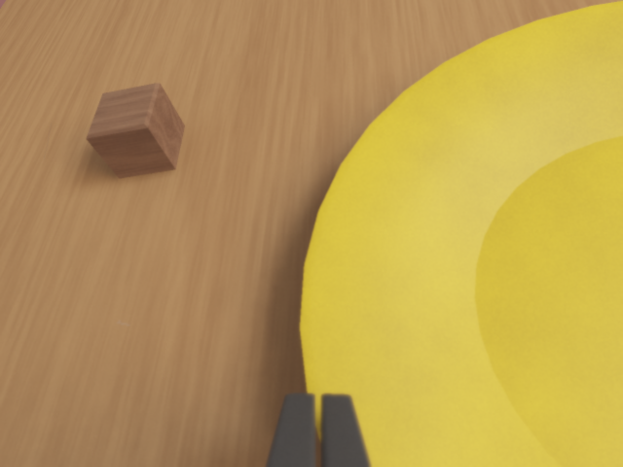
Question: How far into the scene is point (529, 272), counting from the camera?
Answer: 13.1 centimeters

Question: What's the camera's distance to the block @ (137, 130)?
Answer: 17.3 centimeters

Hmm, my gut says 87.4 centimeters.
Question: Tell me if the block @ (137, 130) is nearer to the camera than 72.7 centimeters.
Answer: yes

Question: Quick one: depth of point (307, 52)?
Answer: 21.6 centimeters

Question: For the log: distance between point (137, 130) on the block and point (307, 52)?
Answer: 8.7 centimeters

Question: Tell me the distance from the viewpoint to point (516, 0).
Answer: 20.5 centimeters

